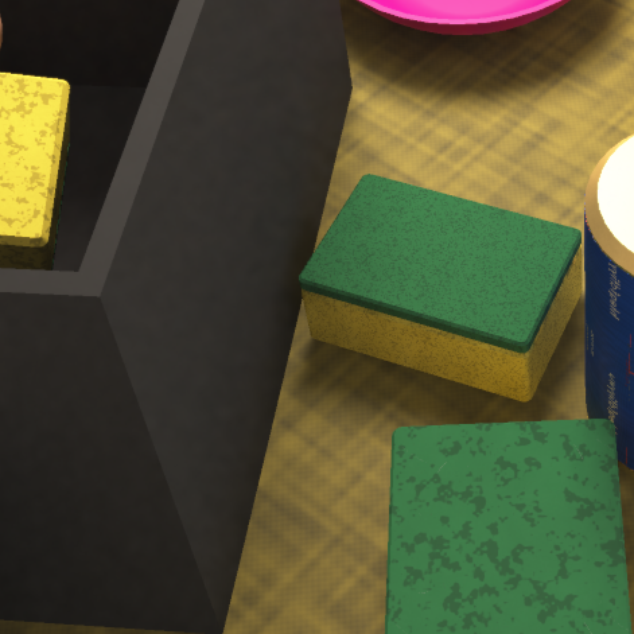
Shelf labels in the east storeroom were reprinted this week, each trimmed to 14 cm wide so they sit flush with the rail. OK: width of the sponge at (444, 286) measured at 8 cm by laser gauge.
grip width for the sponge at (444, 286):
8 cm
